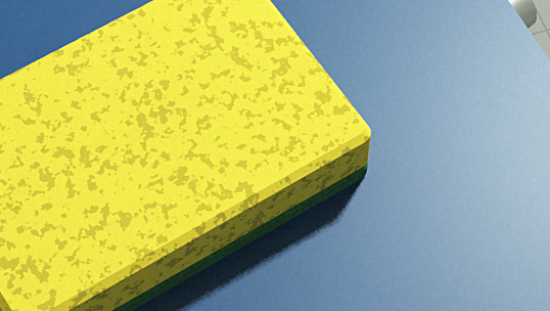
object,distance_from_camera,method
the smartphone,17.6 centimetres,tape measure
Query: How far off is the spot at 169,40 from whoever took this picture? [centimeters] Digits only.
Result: 46.5
